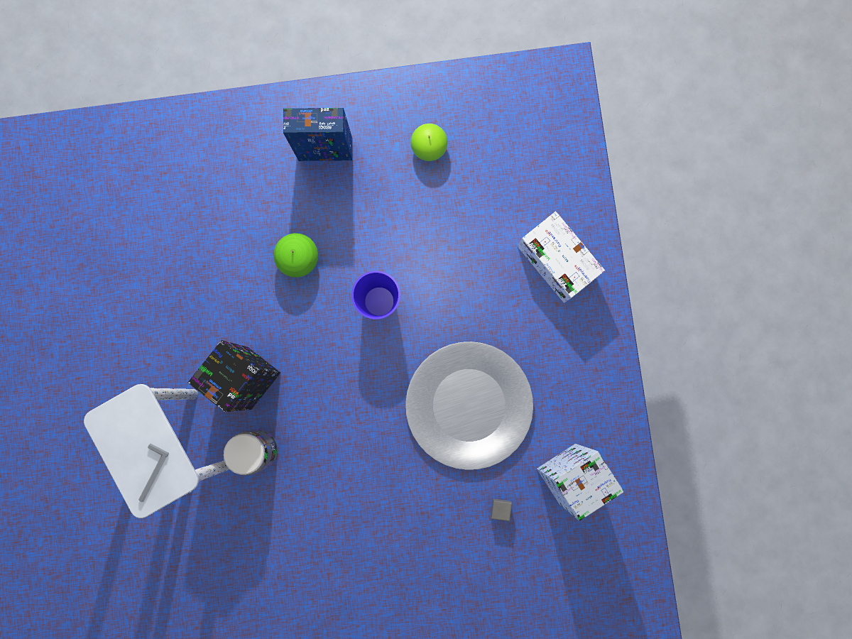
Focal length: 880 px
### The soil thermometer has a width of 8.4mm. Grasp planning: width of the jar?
64mm

